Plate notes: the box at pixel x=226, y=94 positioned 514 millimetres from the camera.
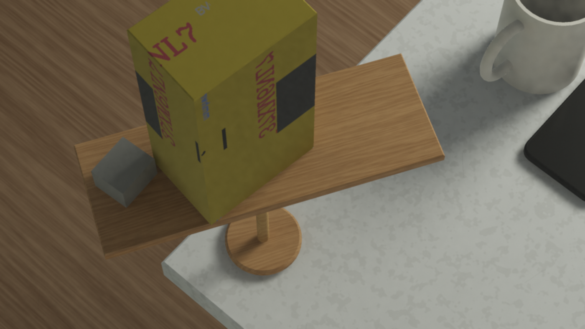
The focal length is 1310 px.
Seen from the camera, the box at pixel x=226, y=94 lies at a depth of 514 millimetres.
